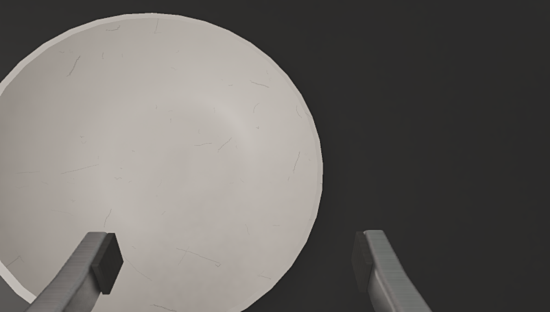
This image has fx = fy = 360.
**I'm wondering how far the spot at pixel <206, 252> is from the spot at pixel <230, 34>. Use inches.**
4.8 inches

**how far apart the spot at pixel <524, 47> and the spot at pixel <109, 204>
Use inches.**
14 inches

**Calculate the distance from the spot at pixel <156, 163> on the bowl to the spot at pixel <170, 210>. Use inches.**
1.1 inches

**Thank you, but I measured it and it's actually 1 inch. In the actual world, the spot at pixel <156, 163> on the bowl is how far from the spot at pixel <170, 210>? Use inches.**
1 inch

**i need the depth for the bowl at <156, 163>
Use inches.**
7.3 inches

